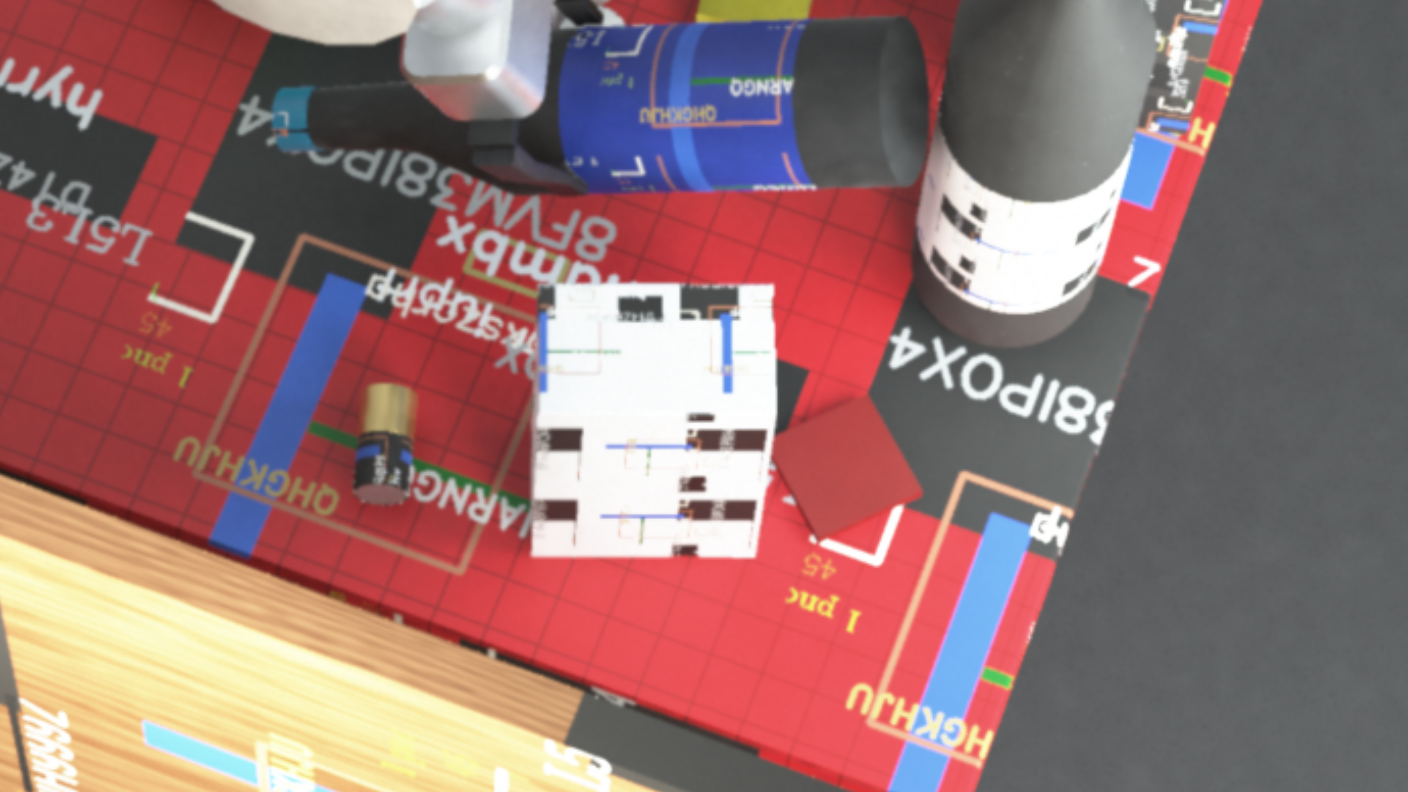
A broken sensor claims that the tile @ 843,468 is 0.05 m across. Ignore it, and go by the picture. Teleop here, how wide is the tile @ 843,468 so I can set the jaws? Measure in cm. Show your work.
Depth ≈ 239.4 cm
Endpoints: (790, 494), (893, 443)
Apparent size = sqrt((893 - 790)^2 + (494 - 443)^2) = 115 px
Focal length ≈ 5190 px
Real size = depth * apparent size / focal length = 239.4 * 115 / 5190 = 5.3 cm
